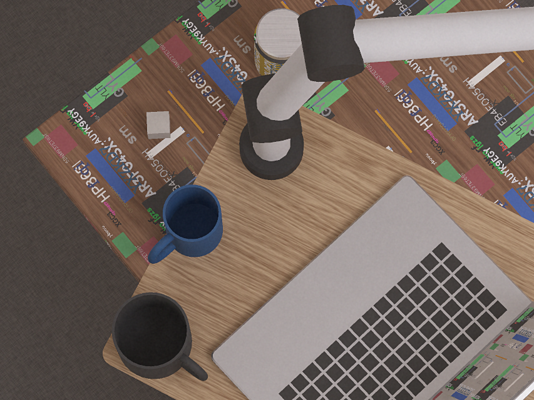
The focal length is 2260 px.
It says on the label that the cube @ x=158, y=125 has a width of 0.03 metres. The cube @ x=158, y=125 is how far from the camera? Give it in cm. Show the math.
Actual span ≈ 3.0 cm, as given
Edges: (147, 125), (170, 124)
Span in the image = √((170 − 147)² + (125 − 124)²) = 23 px
Depth = focal length × actual span / span in the image = 2260 × 3.0 / 23 = 294.8 cm
